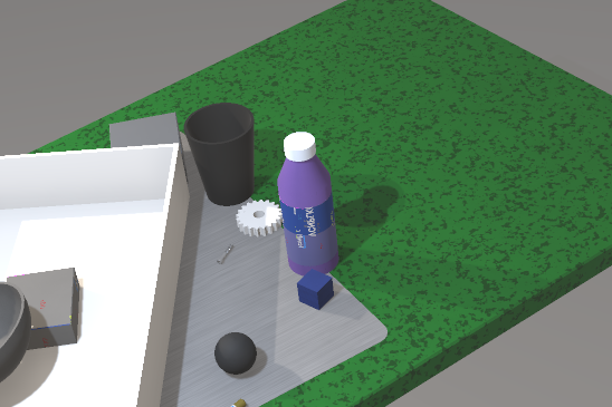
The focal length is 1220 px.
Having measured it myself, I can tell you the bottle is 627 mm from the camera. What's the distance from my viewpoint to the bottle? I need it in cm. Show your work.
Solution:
Depth ≈ 62.7 cm (your figure)
Answer: 62.7 cm
